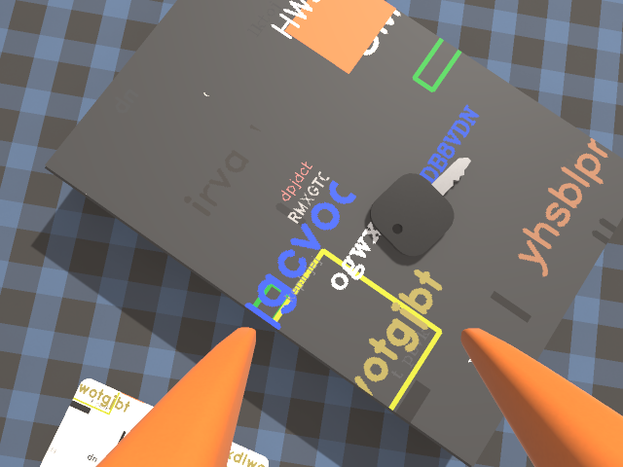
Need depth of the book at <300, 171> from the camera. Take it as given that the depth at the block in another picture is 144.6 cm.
15.7 cm
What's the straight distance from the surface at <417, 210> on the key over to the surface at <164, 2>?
15.2 cm
